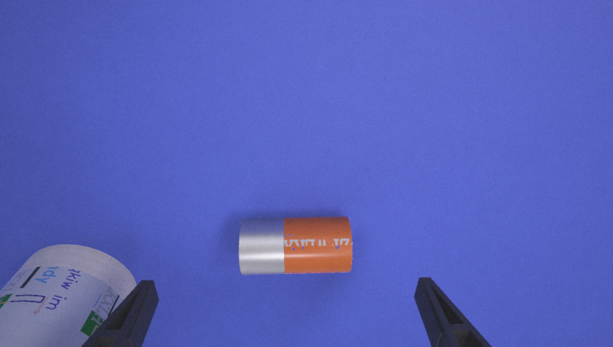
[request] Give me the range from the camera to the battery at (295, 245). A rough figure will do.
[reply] Around 16 centimeters.
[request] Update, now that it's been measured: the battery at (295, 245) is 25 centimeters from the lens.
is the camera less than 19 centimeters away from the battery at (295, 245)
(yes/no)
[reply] No.
